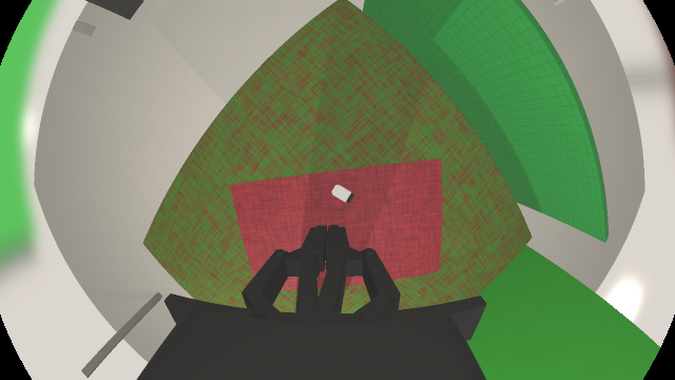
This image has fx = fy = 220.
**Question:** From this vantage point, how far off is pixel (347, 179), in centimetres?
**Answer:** 44.2cm.

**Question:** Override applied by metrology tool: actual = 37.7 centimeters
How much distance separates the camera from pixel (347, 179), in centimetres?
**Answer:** 37.7cm.

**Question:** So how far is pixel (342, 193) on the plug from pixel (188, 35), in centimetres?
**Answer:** 147.4cm.

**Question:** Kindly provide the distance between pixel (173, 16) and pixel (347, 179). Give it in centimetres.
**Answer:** 171.5cm.

